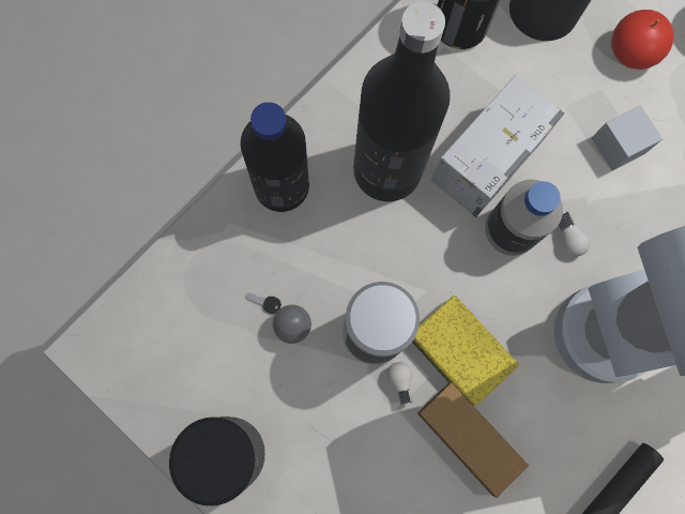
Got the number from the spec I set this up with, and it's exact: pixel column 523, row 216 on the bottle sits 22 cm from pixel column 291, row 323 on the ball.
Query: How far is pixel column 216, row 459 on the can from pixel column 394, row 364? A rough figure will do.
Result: 18 cm
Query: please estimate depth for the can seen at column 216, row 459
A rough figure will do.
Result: 54 cm from the camera.
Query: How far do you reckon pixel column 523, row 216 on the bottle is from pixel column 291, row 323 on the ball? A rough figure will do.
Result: Based on your figure, 22 cm.
